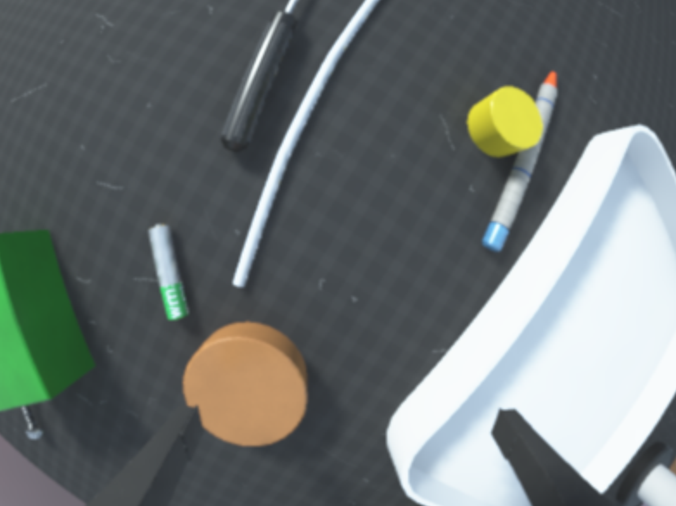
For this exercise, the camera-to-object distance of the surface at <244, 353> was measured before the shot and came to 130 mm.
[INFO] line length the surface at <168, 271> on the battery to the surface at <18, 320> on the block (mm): 82
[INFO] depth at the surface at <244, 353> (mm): 130
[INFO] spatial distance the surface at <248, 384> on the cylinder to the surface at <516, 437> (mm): 109
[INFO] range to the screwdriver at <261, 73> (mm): 130
